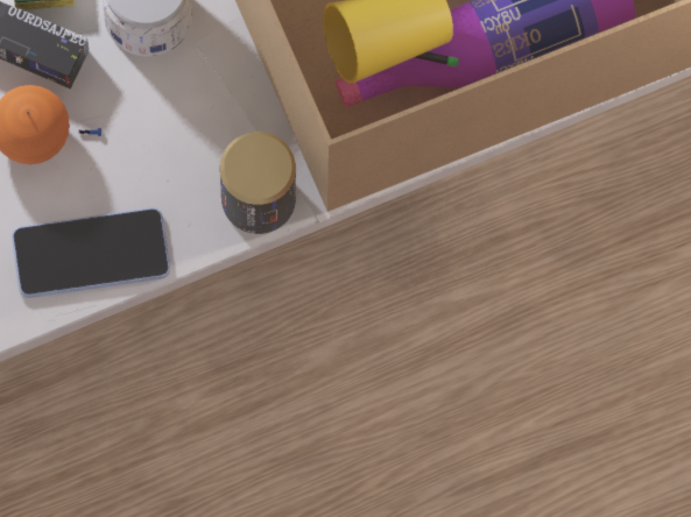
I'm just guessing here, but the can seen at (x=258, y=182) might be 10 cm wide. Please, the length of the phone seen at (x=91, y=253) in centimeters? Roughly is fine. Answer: Roughly 15 cm.
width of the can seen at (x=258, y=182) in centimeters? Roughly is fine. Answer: Roughly 7 cm.
